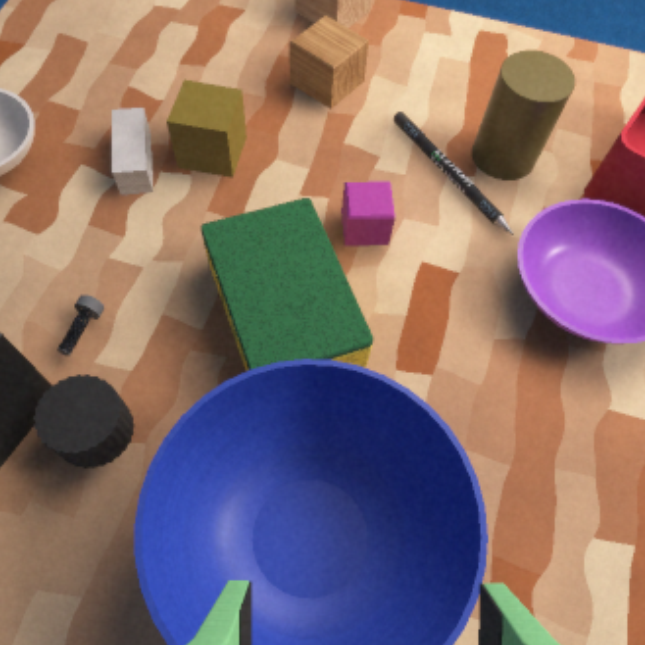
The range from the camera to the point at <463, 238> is 38.9cm.
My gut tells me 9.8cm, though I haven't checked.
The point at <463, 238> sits 38.9cm from the camera.
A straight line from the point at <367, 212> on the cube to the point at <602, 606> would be 25.3cm long.
